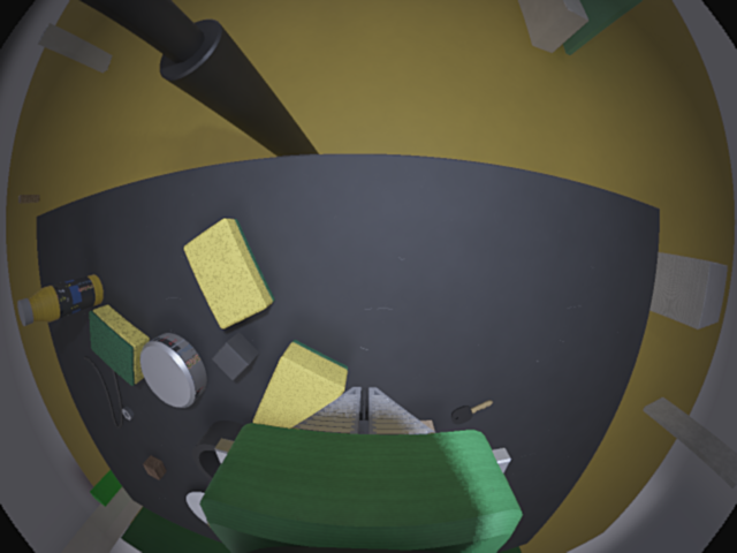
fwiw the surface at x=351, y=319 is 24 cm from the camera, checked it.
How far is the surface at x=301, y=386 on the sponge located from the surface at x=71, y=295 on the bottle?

31.9 cm

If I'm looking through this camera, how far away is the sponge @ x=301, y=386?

21 cm.

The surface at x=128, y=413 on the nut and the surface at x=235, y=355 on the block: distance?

I get 30.5 cm.

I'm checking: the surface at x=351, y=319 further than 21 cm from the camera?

yes

